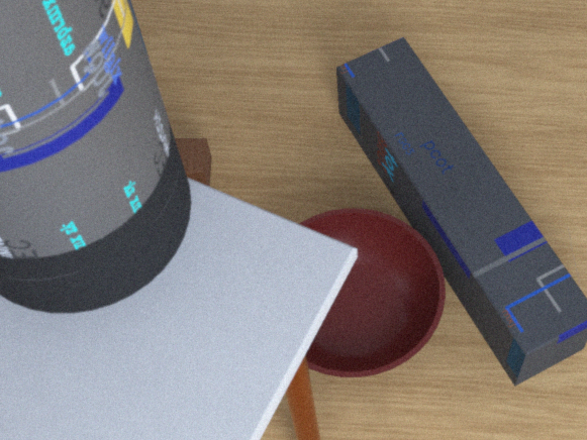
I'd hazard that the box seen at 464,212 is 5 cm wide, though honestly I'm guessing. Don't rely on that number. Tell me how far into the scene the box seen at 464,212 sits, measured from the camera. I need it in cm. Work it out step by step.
Actual span ≈ 5.5 cm
Opposite edges: (420, 233), (503, 180)
Span in the image = √((503 − 420)² + (233 − 180)²) = 98 px
Focal length ≈ 1050 px
Distance from the camera = focal length × actual span ÷ span in the image = 1050 × 5.5 ÷ 98 = 58.9 cm
